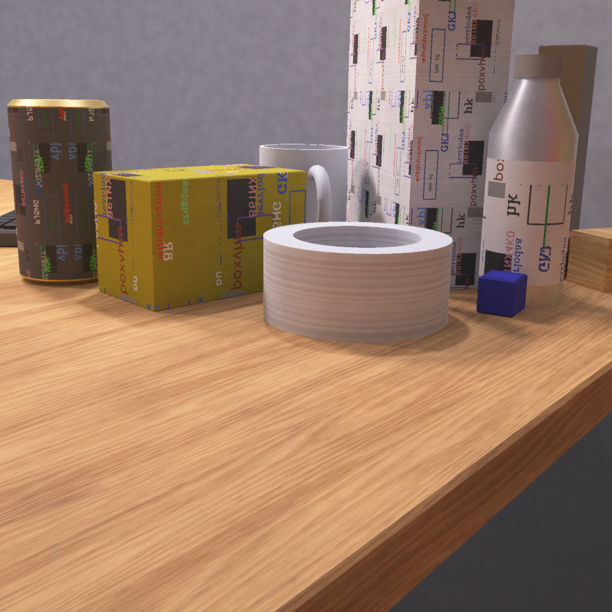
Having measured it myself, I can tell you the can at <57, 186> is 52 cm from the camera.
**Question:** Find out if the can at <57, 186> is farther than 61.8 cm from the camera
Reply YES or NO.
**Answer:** NO.

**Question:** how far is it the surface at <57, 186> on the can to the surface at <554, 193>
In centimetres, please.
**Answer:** 31.4 cm.

